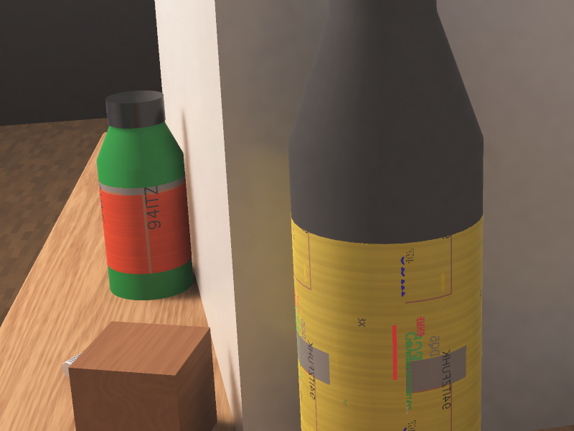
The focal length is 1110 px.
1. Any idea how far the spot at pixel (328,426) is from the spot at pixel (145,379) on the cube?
A string stretched from the spot at pixel (145,379) on the cube to the spot at pixel (328,426) would measure 9.1 cm.
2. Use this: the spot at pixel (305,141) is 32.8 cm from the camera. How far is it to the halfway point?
Going by the figure you gave, it's 16.4 cm.
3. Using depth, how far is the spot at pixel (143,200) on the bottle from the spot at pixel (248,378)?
Measured point to point, the spot at pixel (143,200) on the bottle and the spot at pixel (248,378) are 18 cm apart.
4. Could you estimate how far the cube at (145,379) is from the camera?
Relative to the camera, the cube at (145,379) sits at a depth of 41.2 cm.
